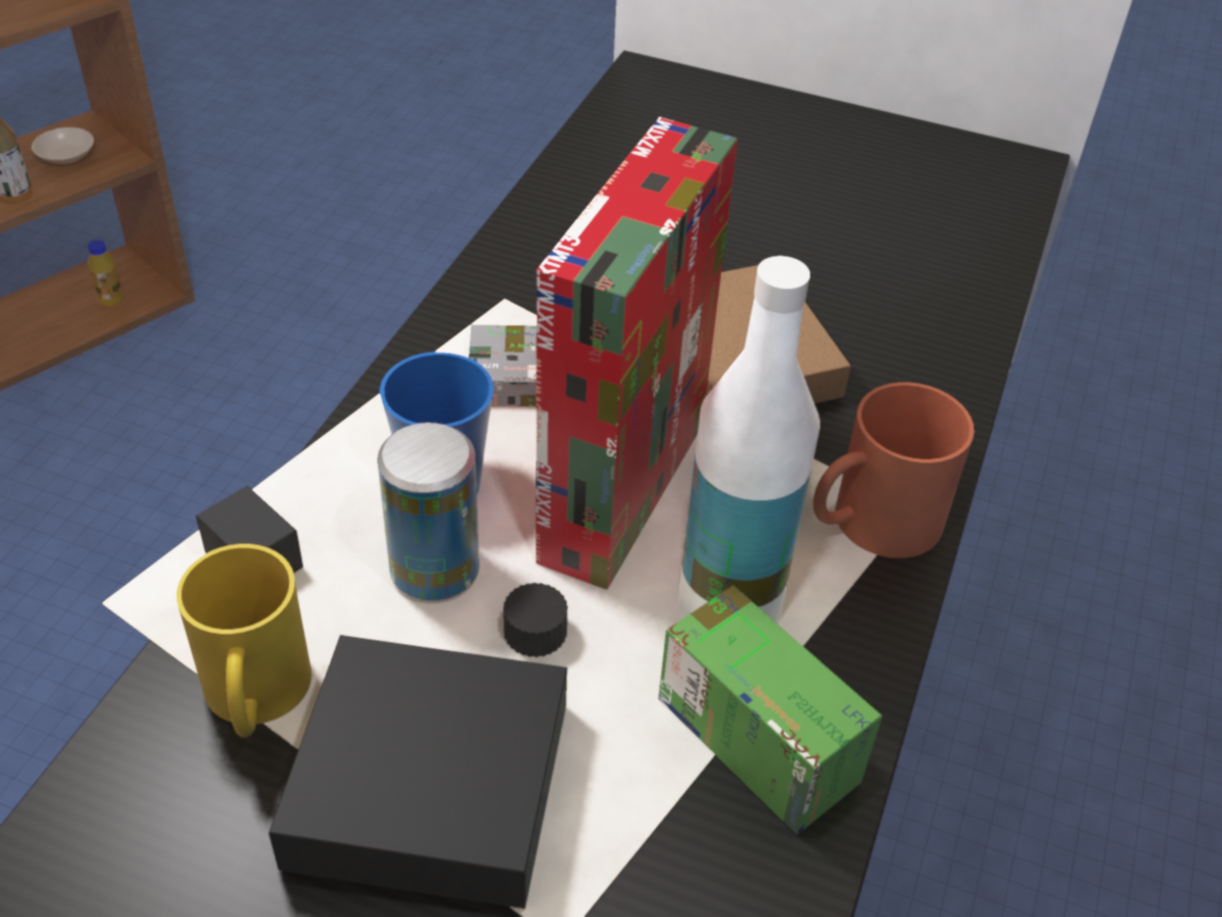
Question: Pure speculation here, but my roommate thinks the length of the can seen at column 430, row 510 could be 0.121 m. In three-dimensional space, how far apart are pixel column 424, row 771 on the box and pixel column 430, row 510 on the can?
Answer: 0.175 m

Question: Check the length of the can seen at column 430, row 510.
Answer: 0.131 m

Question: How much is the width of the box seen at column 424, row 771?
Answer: 0.157 m

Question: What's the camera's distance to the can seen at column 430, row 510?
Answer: 0.916 m

